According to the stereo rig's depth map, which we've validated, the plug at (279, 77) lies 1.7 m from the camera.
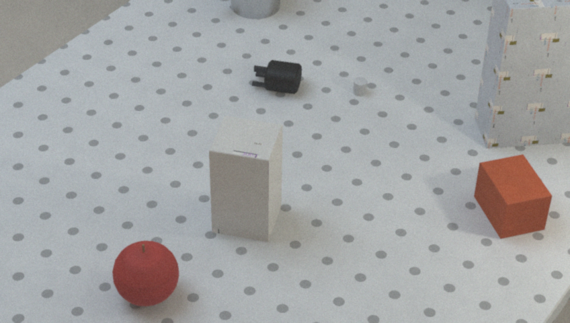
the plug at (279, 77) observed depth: 1.7 m
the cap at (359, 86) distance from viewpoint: 1.71 m
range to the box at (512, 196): 1.47 m
